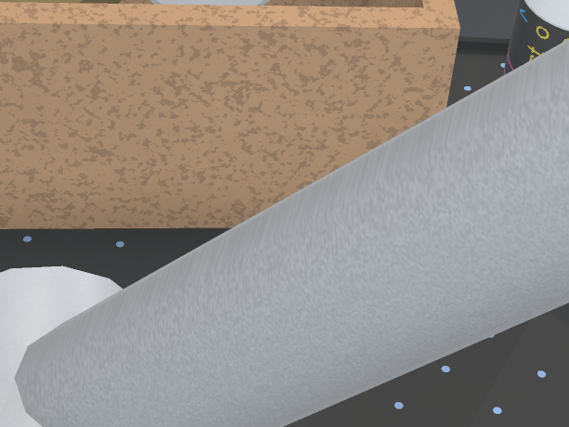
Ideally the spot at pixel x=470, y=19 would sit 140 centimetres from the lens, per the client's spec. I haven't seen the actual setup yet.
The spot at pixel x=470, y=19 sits 80.4 centimetres from the camera.
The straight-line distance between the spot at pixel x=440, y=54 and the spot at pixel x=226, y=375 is 24.4 centimetres.
